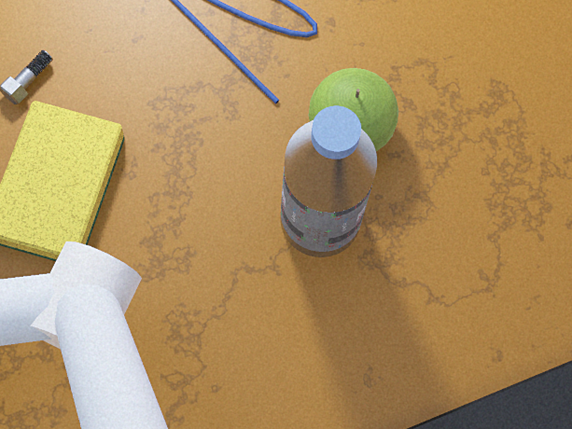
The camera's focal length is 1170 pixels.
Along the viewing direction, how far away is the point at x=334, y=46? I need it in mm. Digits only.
927
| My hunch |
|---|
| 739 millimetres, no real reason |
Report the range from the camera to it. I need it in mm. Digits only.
927
